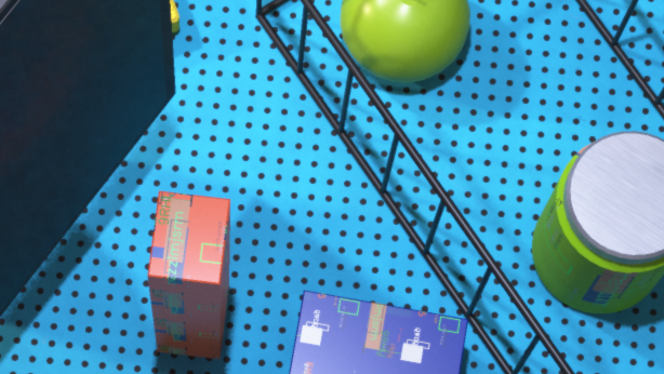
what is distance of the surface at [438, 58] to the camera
Around 1.38m.
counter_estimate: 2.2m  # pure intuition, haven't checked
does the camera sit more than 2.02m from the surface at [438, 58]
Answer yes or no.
No.
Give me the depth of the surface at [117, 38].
It's about 1.133m away.
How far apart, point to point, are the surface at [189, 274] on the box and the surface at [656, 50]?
I get 0.393m.
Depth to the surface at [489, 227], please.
I'd say 1.406m.
